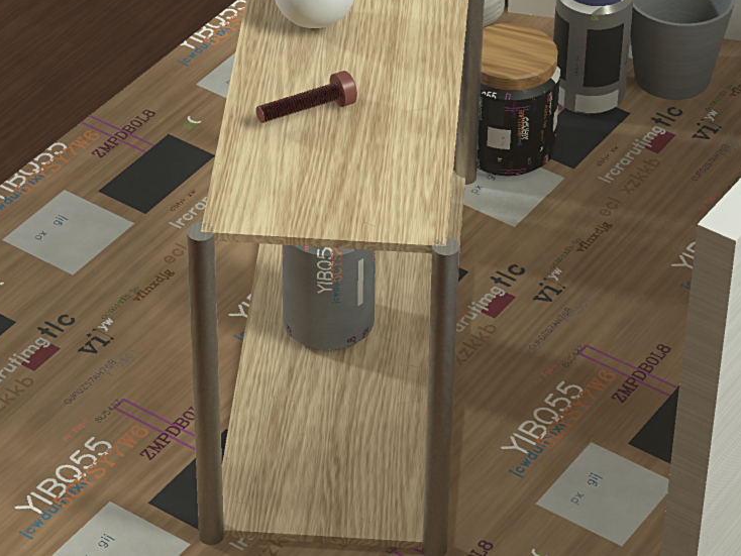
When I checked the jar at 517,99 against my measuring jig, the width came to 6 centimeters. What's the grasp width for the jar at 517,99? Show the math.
True size: about 6.0 cm (from the question)
Answer: 6.0 cm
